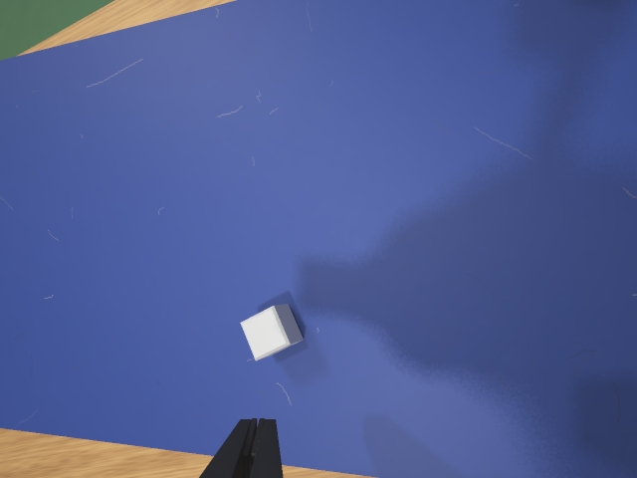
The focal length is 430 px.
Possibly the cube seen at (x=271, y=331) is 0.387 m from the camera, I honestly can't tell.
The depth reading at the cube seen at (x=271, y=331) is 0.231 m.
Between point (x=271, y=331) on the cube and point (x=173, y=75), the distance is 0.189 m.
